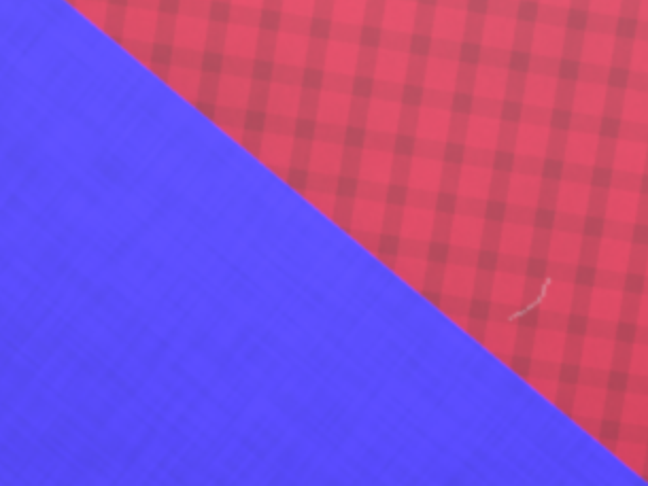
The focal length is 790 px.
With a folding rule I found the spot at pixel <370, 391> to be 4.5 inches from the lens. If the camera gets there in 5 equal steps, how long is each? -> Going by the figure you gave, it's 0.9 inches.
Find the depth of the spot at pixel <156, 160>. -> It's 4.6 inches away.
